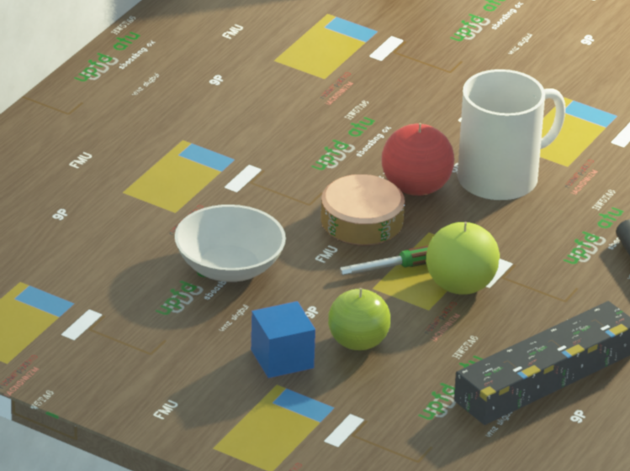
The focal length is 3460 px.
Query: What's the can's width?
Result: 0.08 m
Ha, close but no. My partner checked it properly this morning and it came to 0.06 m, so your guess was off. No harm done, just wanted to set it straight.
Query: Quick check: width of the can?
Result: 0.06 m
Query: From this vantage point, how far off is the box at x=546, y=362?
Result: 2.41 m
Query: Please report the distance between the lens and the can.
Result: 2.54 m
